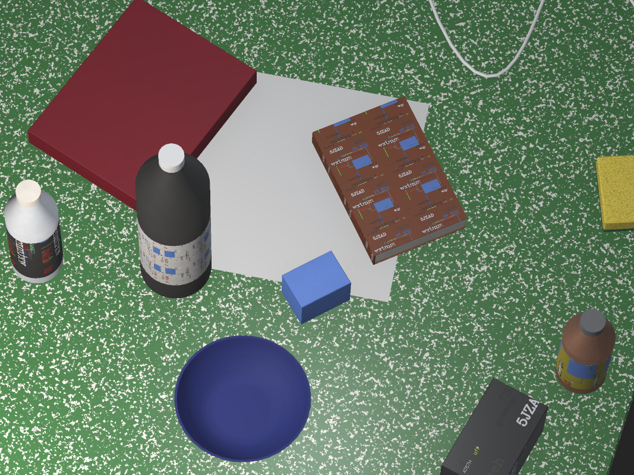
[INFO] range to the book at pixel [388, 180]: 13.7 feet
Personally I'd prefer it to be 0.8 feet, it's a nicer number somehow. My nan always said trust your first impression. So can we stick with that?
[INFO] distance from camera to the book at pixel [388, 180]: 13.7 feet
